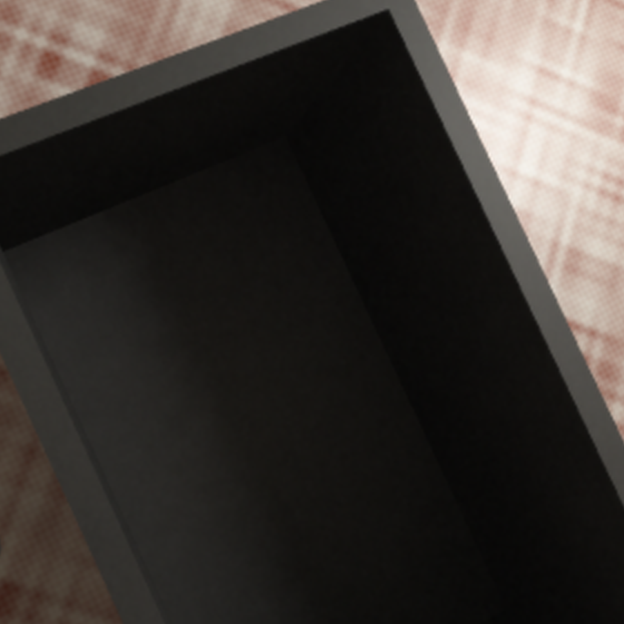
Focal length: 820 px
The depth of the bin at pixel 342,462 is 9 inches.
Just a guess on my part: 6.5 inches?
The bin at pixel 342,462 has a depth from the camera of 9 inches.
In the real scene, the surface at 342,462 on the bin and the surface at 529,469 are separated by 2.3 inches, point to point.
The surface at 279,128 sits 8.5 inches from the camera.
